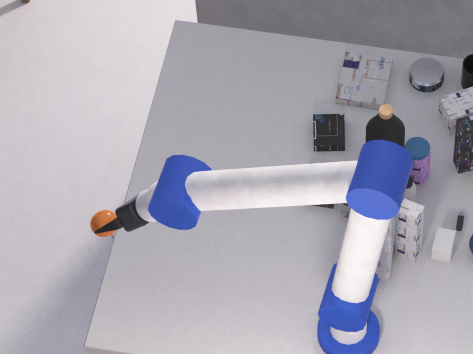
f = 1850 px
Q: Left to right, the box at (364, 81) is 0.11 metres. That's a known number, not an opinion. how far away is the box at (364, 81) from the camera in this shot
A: The camera is 4.17 metres from the box at (364, 81).
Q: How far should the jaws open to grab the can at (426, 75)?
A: 0.08 metres wide.
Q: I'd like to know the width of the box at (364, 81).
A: No need to estimate: it's 0.11 metres.
